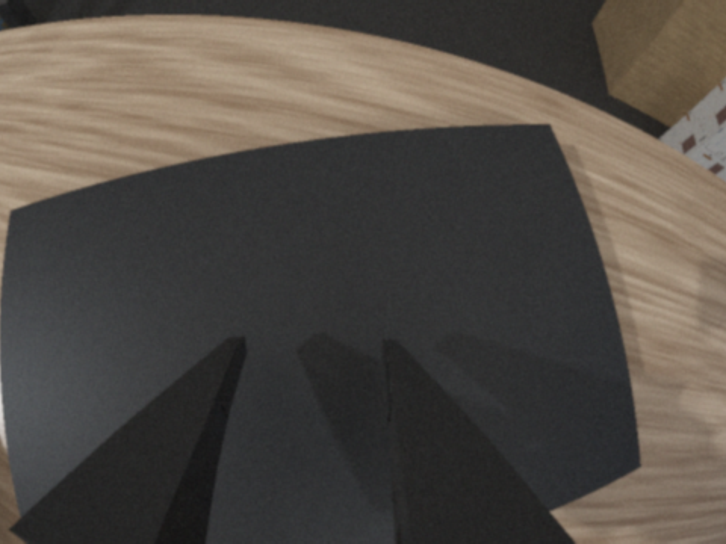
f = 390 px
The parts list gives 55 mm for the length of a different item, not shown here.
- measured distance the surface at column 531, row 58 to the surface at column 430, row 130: 1368 mm
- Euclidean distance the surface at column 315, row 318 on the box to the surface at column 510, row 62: 1362 mm
